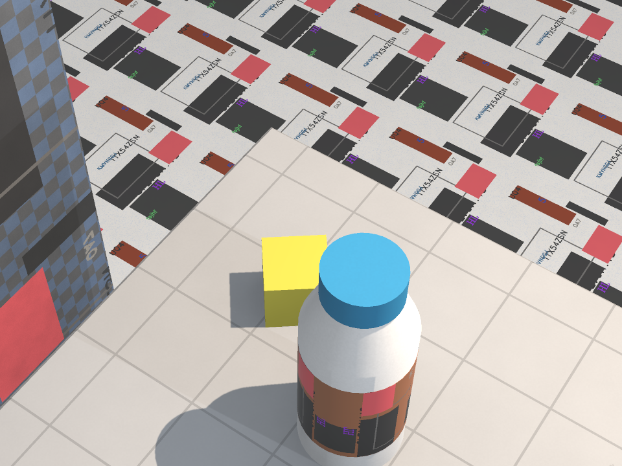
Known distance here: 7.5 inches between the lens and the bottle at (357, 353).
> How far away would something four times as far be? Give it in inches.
30 inches
